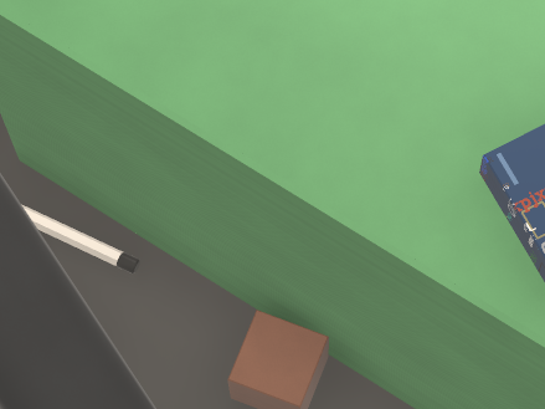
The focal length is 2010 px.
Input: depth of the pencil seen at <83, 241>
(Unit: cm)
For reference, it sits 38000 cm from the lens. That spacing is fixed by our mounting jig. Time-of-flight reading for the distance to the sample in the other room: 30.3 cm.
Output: About 127.2 cm, going by the photo. Is 38000 cm a typo?
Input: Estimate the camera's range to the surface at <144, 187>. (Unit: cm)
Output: 117 cm.
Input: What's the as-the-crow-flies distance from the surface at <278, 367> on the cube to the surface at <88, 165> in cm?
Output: 16.5 cm.
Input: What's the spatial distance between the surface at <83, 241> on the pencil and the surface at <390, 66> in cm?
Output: 31.5 cm.
